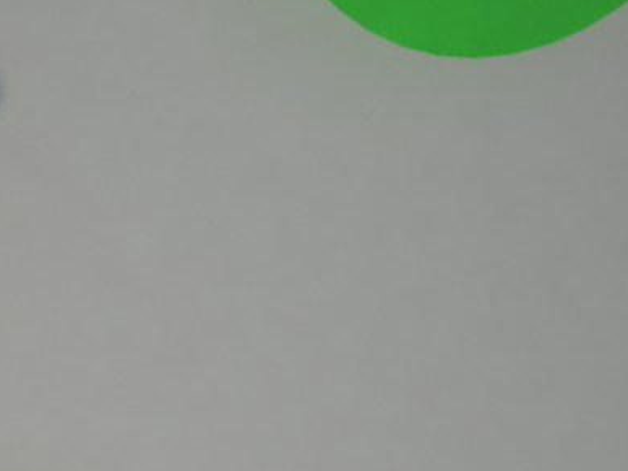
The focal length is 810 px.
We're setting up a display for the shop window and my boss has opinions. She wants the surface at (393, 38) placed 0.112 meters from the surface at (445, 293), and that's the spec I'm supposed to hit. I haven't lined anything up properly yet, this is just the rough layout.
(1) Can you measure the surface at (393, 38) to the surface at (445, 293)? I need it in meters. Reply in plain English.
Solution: The 3D distance between the surface at (393, 38) and the surface at (445, 293) comes to 0.102 meters.
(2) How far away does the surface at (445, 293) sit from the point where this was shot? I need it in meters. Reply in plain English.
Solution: The camera is separated from the surface at (445, 293) by 0.285 meters.
